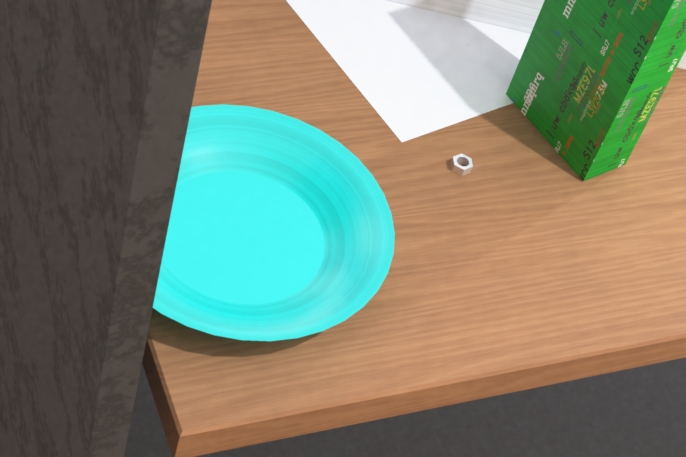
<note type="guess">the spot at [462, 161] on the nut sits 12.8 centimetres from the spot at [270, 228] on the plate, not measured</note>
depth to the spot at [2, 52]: 86.8 centimetres.
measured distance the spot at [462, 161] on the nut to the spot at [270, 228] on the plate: 15.4 centimetres.
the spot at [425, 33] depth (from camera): 109.5 centimetres.
